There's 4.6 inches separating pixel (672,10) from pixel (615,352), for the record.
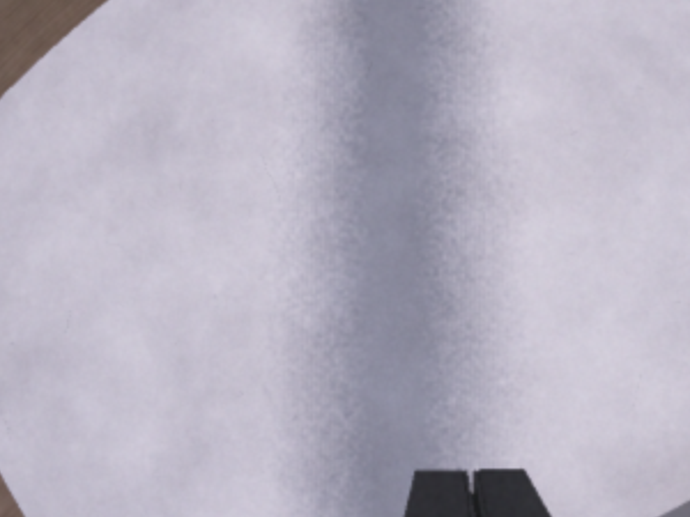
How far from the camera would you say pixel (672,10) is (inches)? The depth of pixel (672,10) is 6.5 inches.
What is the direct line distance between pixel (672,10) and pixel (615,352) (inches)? The direct distance between pixel (672,10) and pixel (615,352) works out to 4.6 inches.
